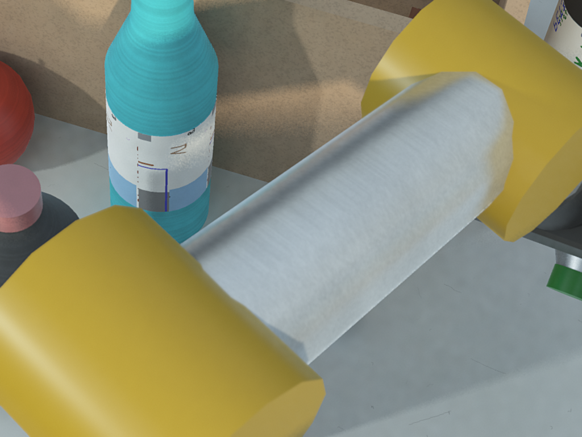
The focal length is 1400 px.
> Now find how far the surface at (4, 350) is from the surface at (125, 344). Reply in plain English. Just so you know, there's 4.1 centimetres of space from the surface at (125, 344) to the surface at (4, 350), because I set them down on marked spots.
It comes to 4.1 centimetres.
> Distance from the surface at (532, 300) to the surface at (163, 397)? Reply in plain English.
Straight line: 60.1 centimetres.
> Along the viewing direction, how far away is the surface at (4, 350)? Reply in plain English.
42.3 centimetres.
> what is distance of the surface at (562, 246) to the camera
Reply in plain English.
It's 75.2 centimetres away.
